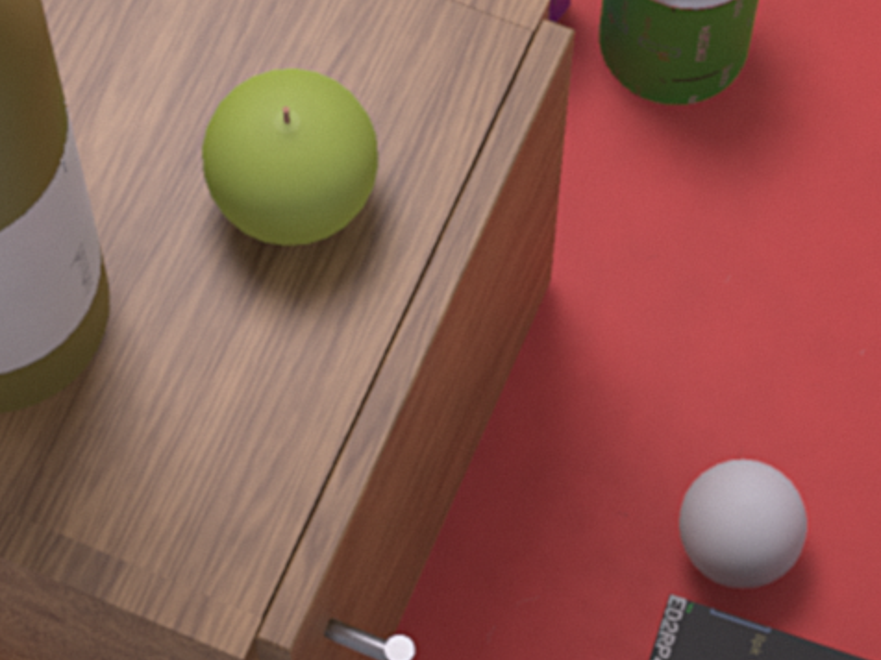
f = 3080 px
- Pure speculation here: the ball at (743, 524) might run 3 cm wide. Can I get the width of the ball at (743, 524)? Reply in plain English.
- roughly 6 cm
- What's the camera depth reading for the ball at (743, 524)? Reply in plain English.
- Approximately 135 cm.
